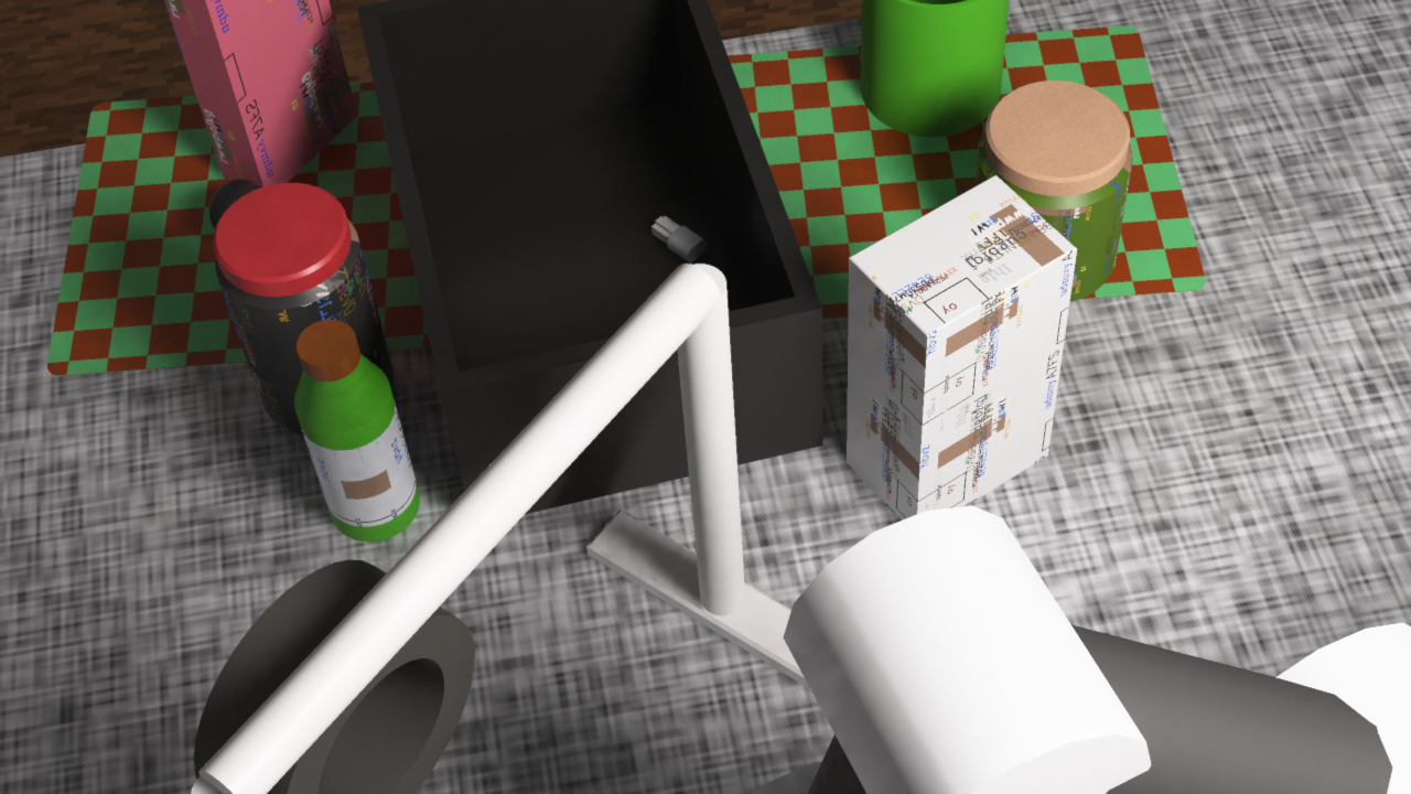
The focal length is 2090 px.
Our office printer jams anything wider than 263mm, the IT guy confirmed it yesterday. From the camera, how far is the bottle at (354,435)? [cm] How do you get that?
Physical size: about 4.9 cm
Endpoints: (307, 443), (398, 417)
Apparent size = sqrt((398 - 307)^2 + (443 - 417)^2) = 95 px
Depth = focal length * physical size / apparent size = 2090 * 4.9 / 95 = 107.8 cm
